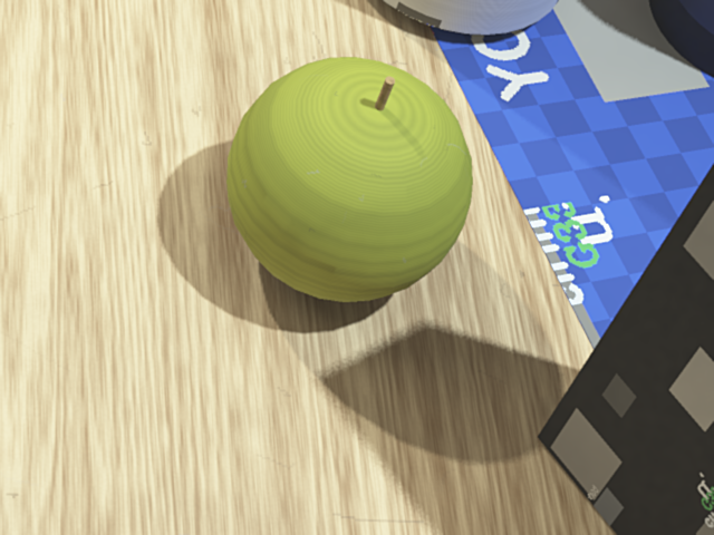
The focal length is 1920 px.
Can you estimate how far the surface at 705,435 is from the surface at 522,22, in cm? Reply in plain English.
~17.6 cm

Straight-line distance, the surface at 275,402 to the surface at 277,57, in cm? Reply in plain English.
My estimate is 11.8 cm.

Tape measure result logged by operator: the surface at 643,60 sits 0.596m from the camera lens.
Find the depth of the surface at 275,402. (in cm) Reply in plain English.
The depth is 48.8 cm.

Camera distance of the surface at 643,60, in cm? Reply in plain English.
59.6 cm.

